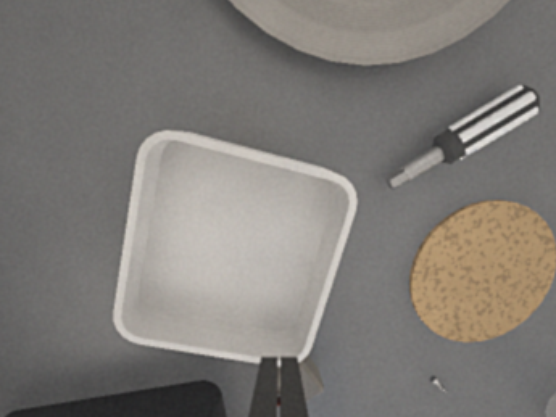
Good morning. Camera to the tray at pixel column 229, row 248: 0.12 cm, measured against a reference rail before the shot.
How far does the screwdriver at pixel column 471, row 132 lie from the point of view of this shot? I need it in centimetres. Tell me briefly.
It's about 19.3 cm away.
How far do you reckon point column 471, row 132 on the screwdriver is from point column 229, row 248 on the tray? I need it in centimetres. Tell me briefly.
It comes to 15.2 cm.
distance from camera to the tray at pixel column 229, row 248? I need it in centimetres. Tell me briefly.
About 21.1 cm, going by the photo. Is 0.12 cm a typo?
